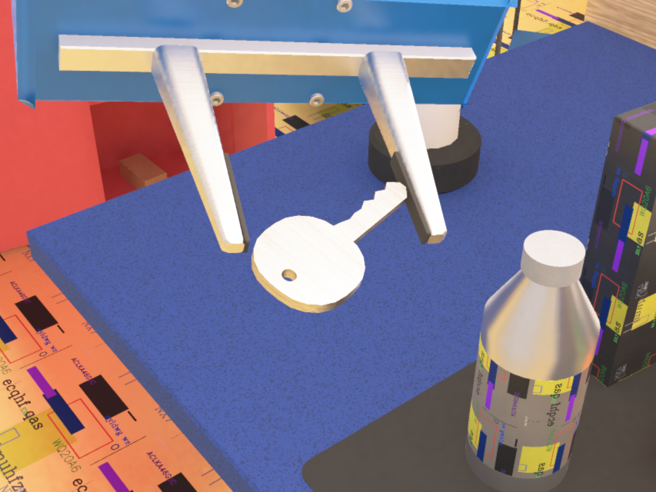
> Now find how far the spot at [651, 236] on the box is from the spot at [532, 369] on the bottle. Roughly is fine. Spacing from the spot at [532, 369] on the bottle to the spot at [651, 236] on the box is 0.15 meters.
0.15 meters
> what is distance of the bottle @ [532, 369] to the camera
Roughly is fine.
about 0.6 meters
